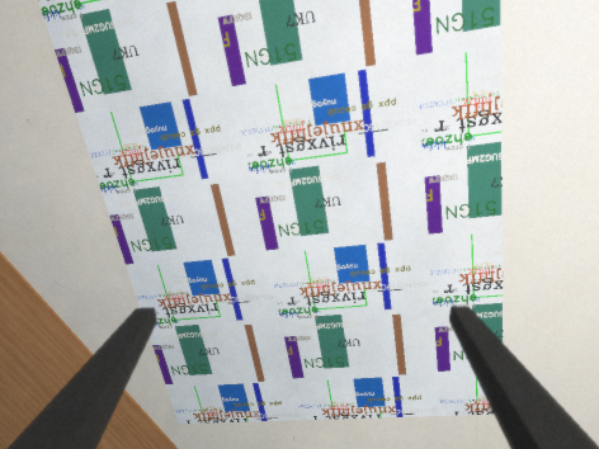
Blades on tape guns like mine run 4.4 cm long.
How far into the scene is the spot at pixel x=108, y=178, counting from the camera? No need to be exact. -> 24 cm
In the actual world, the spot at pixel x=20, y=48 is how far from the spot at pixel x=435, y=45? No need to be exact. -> 20 cm
